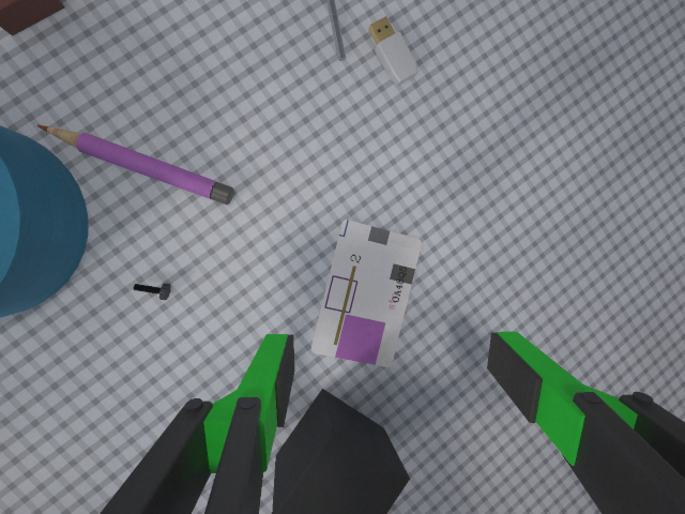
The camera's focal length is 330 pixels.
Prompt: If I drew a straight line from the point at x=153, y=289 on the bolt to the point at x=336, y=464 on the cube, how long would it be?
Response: 13.4 centimetres.

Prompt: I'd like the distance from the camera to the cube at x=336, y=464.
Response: 16.2 centimetres.

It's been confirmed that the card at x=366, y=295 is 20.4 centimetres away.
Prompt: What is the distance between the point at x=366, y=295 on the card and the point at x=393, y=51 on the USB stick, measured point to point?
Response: 14.4 centimetres.

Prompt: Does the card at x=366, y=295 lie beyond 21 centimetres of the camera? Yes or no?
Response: No.

